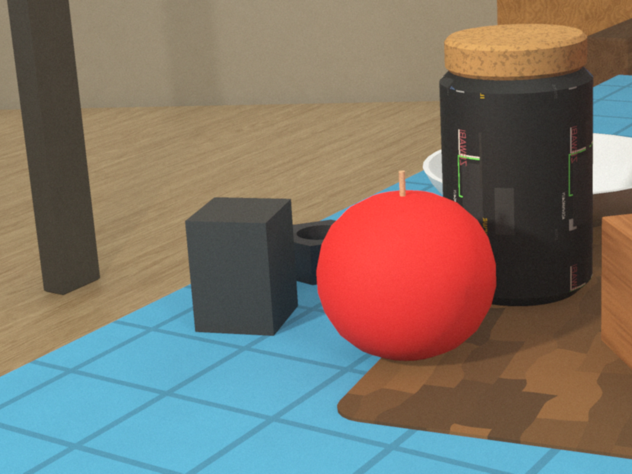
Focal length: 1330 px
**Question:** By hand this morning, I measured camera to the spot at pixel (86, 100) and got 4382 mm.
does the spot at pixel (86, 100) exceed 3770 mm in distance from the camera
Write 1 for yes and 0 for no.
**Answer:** 1

